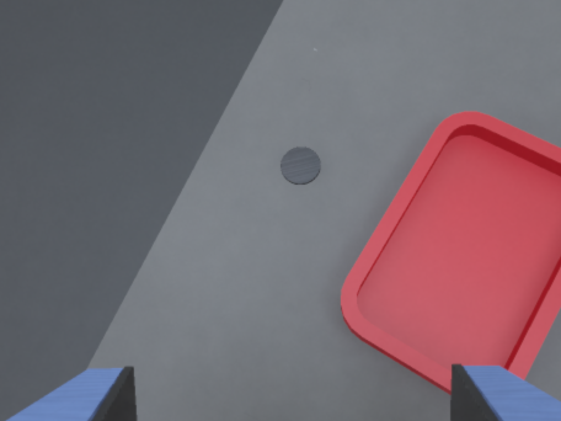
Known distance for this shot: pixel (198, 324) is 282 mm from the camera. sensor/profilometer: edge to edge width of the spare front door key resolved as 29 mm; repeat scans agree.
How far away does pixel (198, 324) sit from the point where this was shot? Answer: 282 mm
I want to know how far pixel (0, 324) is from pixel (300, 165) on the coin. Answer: 170 mm
